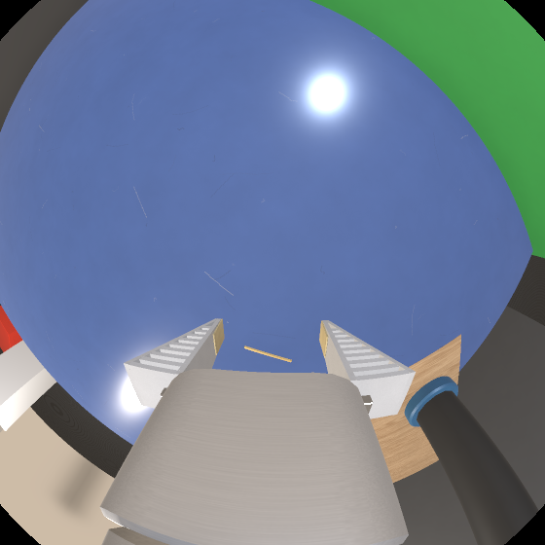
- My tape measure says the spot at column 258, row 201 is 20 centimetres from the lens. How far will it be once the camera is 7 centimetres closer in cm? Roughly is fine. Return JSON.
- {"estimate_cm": 13}
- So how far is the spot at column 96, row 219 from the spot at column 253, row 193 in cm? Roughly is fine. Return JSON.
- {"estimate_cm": 19}
